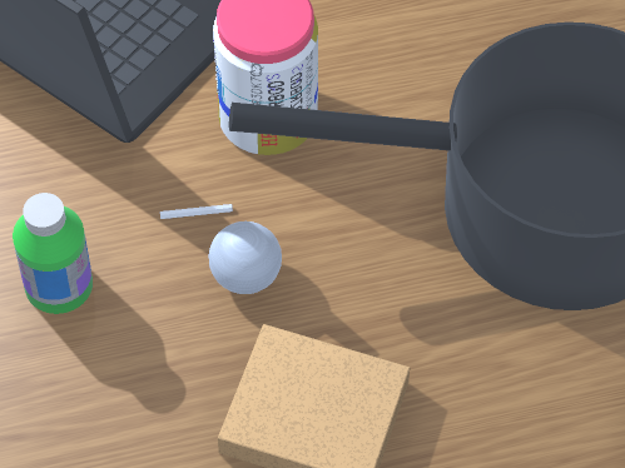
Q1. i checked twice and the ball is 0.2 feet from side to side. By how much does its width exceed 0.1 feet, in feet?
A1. 0.1

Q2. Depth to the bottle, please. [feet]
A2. 5.5

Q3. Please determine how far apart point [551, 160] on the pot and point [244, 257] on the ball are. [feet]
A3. 1

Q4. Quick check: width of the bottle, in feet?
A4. 0.2

